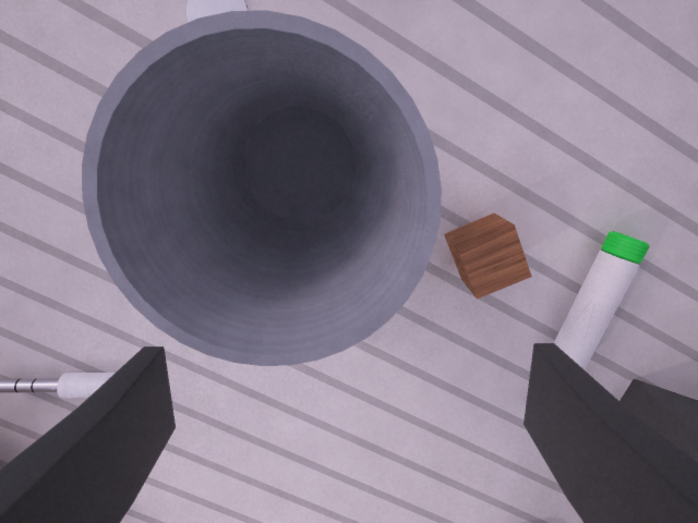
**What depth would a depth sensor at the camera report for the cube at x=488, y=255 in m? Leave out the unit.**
0.178

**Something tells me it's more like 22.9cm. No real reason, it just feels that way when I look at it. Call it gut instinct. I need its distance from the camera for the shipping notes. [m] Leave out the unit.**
0.178

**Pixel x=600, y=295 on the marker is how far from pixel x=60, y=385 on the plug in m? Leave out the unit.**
0.244

